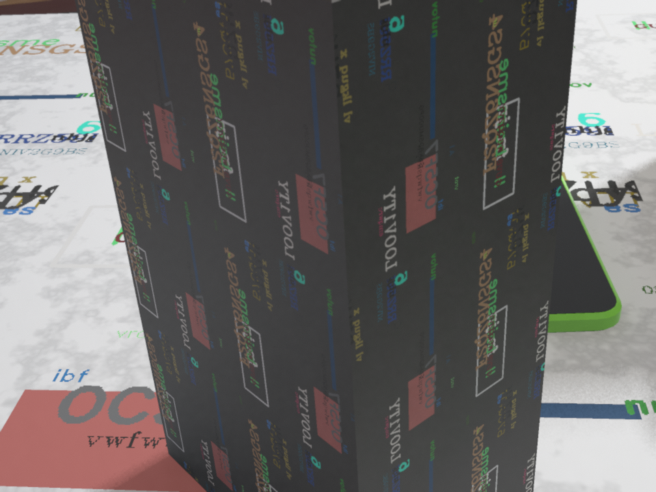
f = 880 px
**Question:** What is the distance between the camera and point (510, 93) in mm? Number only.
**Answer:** 173

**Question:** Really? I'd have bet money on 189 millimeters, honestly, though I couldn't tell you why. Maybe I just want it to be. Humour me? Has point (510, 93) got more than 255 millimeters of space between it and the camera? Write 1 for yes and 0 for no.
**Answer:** 0

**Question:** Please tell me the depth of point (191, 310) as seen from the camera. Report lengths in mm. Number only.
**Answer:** 222

